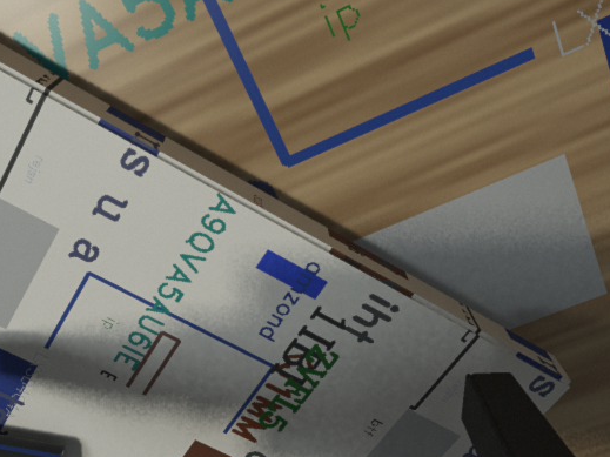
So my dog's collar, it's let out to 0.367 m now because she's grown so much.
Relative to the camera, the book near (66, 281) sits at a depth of 0.133 m.
